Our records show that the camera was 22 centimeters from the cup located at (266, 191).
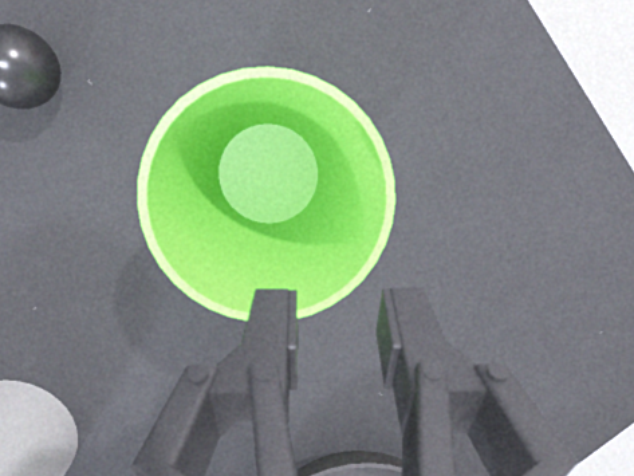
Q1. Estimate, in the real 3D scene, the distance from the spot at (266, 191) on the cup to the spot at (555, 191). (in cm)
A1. 15.1 cm

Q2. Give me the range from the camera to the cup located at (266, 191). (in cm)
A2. 22 cm

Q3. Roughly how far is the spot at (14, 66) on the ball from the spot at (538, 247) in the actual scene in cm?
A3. 25.6 cm

